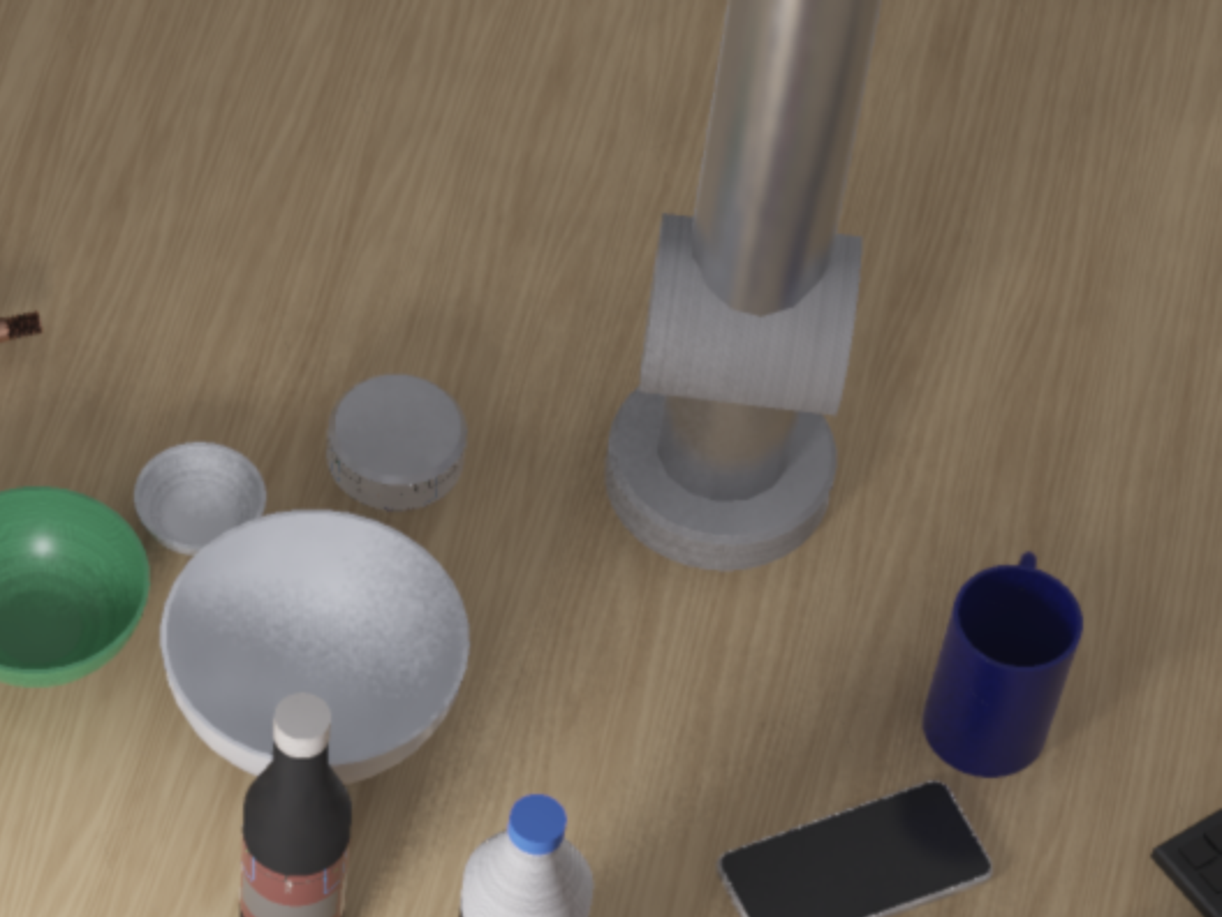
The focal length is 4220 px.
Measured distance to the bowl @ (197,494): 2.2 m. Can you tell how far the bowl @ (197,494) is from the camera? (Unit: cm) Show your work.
Depth = 220.0 cm, as given
No estimate is needed, so the answer is 220.0 cm.
